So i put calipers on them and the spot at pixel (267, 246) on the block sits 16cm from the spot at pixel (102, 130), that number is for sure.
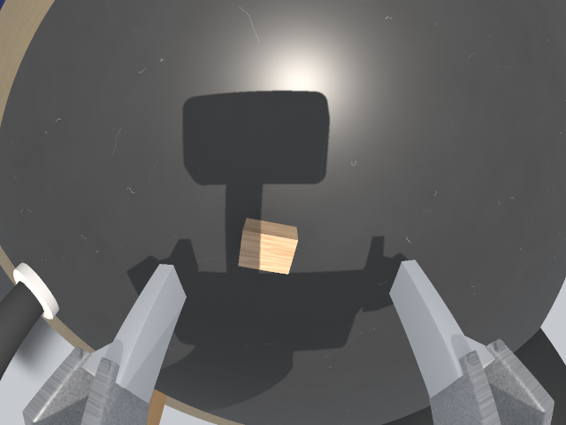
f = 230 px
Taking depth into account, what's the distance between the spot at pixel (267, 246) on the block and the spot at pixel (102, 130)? I get 16cm.
